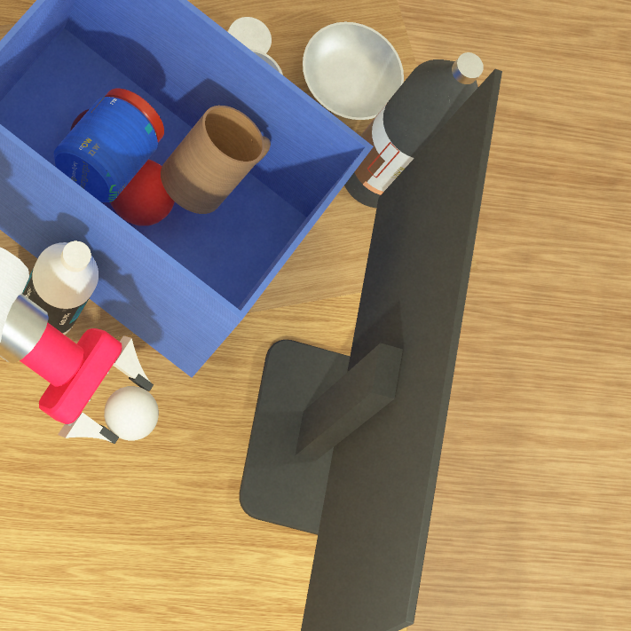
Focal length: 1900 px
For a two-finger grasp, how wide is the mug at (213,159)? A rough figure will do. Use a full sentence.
The width across the mug at (213,159) works out to 8cm.
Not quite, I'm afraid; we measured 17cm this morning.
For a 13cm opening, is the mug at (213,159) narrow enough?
no
